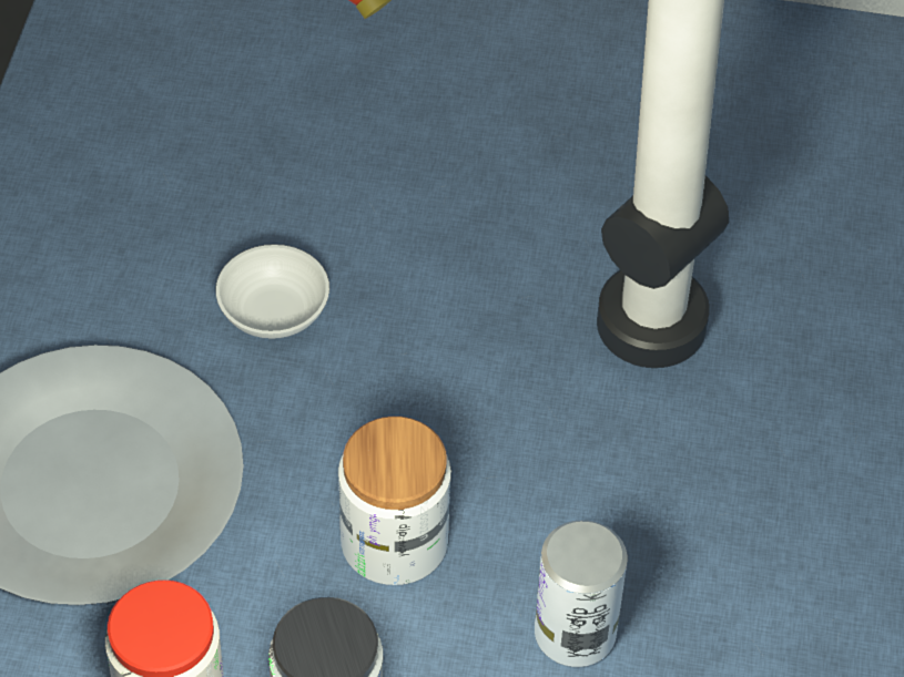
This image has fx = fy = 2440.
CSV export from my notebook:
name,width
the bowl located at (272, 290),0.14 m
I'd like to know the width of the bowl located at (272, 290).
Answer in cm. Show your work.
Real size ≈ 14.0 cm (as stated)
There's nothing to calculate: the width is 14.0 cm.
